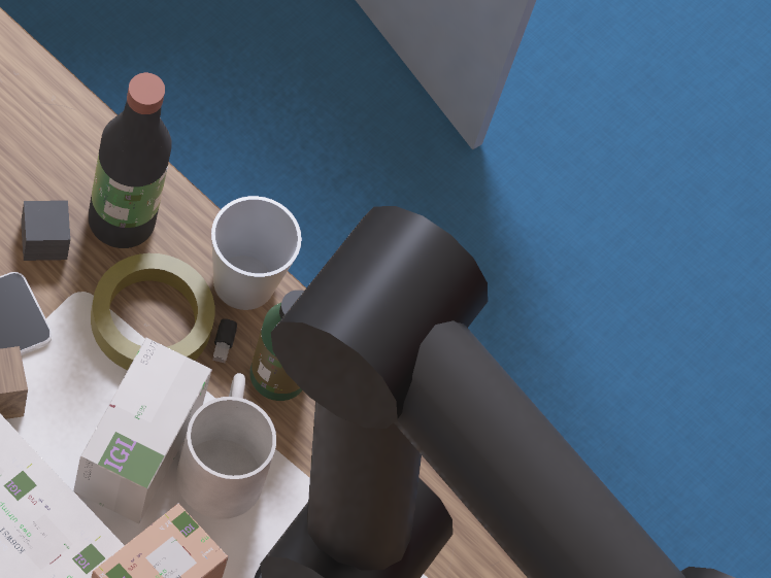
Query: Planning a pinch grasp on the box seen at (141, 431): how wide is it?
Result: 0.07 m.
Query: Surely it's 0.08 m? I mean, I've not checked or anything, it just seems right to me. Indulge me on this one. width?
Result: 0.07 m.
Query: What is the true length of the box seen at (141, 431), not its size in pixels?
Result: 0.14 m.
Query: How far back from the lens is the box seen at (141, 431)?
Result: 2.87 m.
